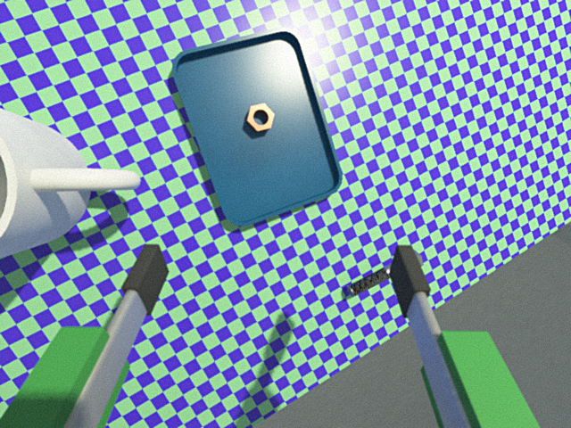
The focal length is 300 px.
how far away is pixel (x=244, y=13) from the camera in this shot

Depth: 204 mm.

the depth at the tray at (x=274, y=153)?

About 213 mm.

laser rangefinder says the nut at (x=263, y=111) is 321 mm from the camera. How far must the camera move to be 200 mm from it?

That would be 121 mm.

